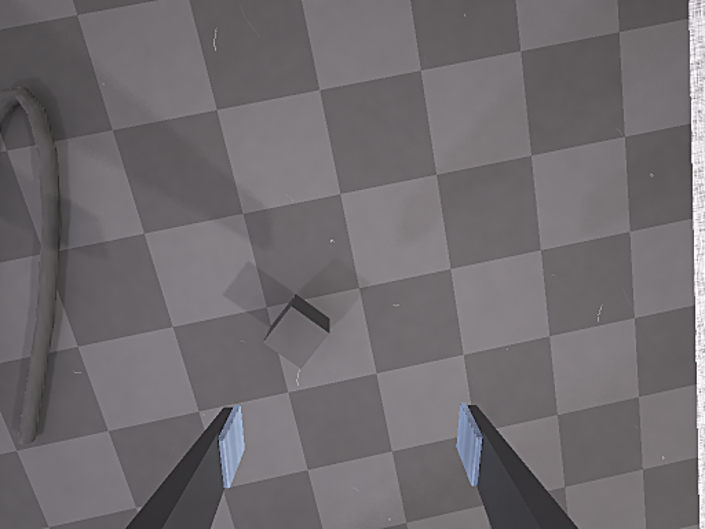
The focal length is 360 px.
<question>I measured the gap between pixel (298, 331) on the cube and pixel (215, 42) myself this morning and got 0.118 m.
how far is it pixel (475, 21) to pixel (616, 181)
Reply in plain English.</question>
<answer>It comes to 0.092 m.</answer>
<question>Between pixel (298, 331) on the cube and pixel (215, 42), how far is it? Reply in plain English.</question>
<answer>0.118 m, going by the figure you gave.</answer>
